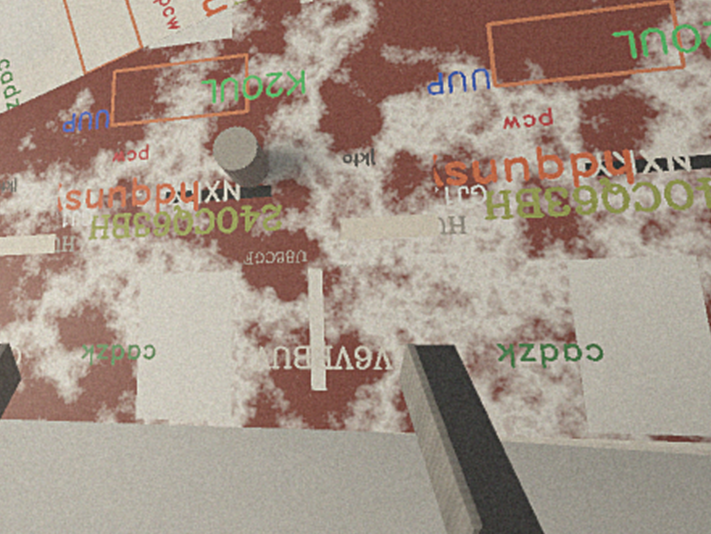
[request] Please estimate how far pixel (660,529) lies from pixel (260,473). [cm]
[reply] Measured in 3D, the distance from pixel (660,529) to pixel (260,473) is 68.9 cm.
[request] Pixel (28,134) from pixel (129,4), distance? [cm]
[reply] As the crow flies, pixel (28,134) to pixel (129,4) is 7.6 cm.
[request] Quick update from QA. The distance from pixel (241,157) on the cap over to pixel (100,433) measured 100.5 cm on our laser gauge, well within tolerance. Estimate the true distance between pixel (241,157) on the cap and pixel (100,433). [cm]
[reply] The straight-line distance between pixel (241,157) on the cap and pixel (100,433) is 100.5 cm.
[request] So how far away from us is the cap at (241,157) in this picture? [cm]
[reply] In camera coordinates, the cap at (241,157) has a depth of 16.1 cm.
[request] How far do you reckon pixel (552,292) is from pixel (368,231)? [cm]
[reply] Measured in 3D, the distance from pixel (552,292) to pixel (368,231) is 6.1 cm.
